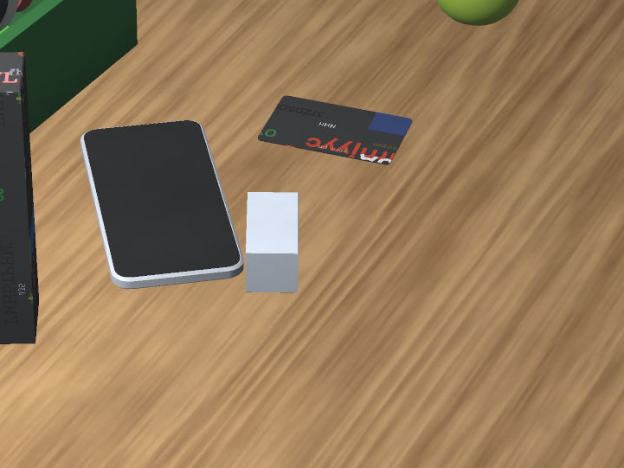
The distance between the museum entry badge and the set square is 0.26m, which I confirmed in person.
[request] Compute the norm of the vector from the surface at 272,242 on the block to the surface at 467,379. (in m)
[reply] 0.14m
